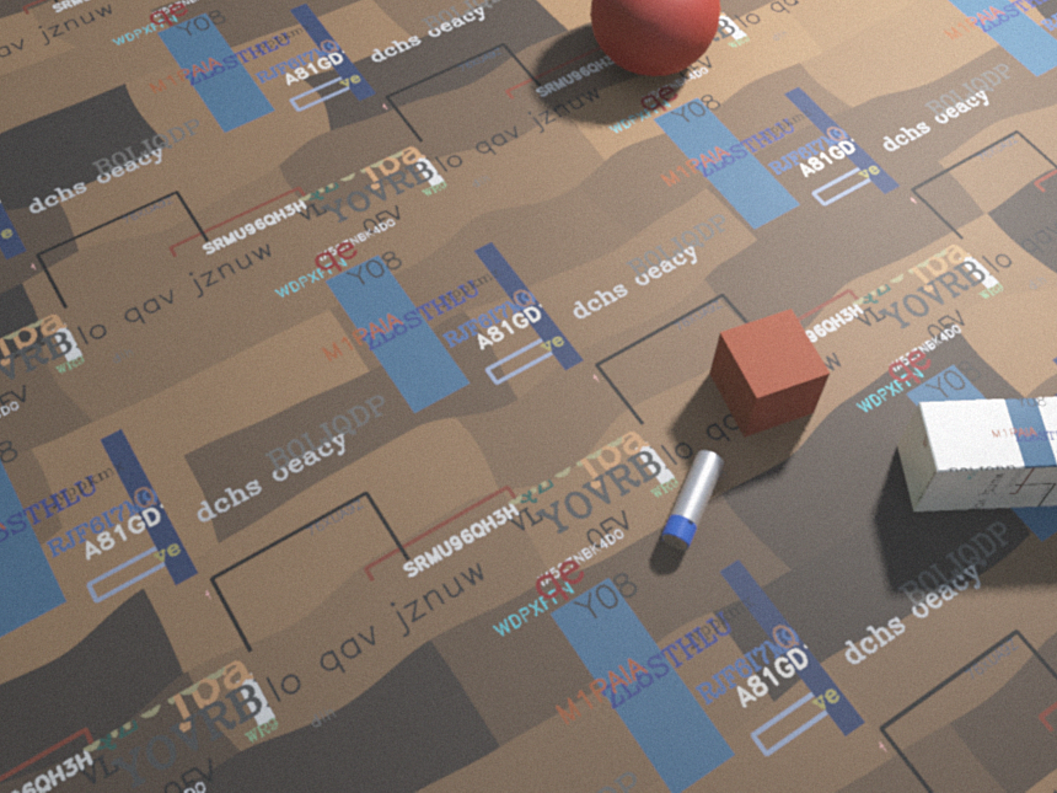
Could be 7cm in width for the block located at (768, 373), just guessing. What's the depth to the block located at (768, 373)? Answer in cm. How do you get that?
Physical span ≈ 5.4 cm
Endpoints: (719, 389), (817, 354)
Apparent span = √((817 − 719)² + (389 − 354)²) = 104 px
Focal length ≈ 1380 px
Distance = focal length × physical span / apparent span = 1380 × 5.4 / 104 = 71.7 cm
